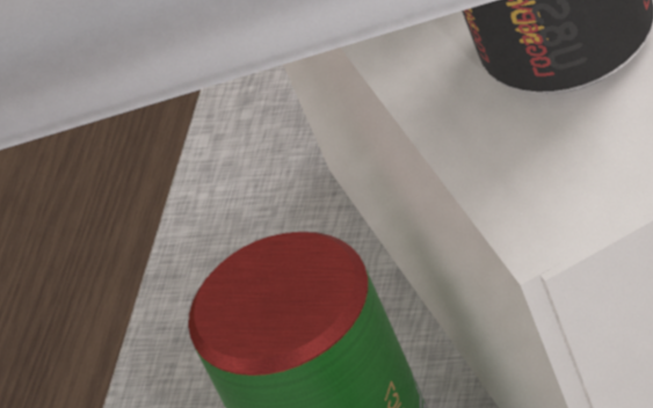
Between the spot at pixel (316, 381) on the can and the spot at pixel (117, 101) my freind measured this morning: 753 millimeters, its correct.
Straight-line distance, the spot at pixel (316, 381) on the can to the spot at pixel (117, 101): 753 millimeters.
